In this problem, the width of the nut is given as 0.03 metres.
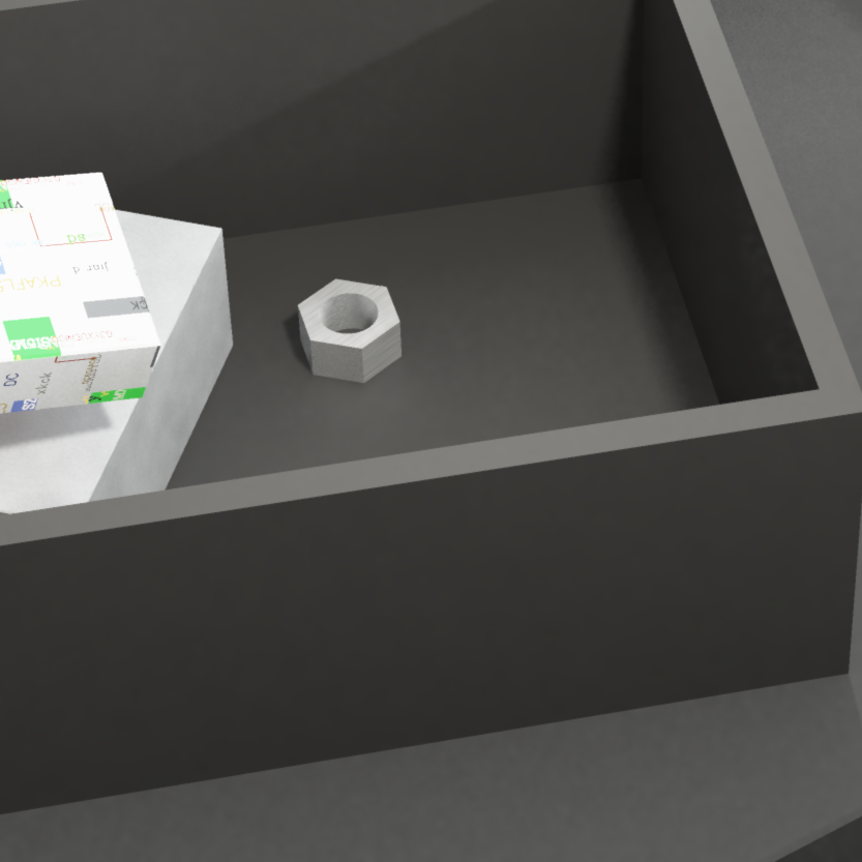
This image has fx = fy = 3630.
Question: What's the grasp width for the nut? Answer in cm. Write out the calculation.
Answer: Actual size = 3.0 cm (given)
So the width is 3.0 cm.
